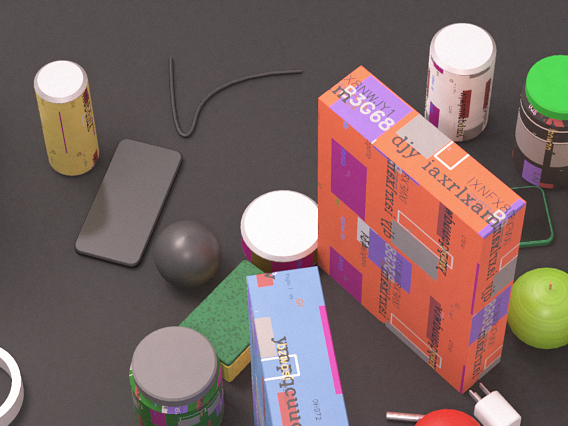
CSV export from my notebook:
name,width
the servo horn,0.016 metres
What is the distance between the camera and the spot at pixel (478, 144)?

2.03 metres

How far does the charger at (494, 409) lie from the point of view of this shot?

1.83 metres

